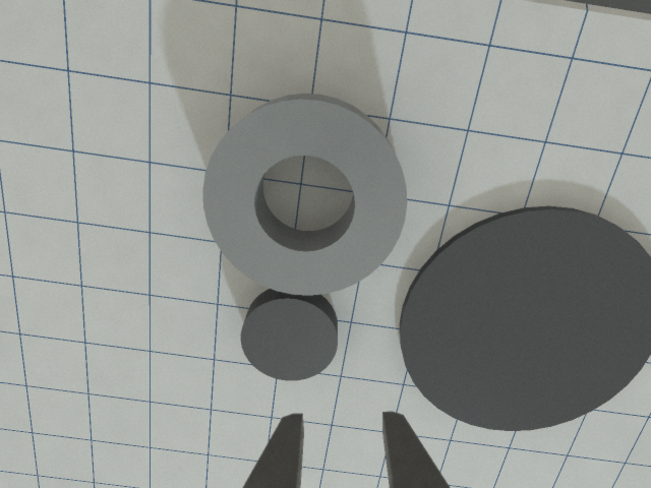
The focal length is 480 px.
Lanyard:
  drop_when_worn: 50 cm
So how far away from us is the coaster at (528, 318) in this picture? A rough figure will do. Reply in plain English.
The depth is 18 cm.

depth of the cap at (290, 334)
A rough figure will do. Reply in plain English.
18 cm from the camera.

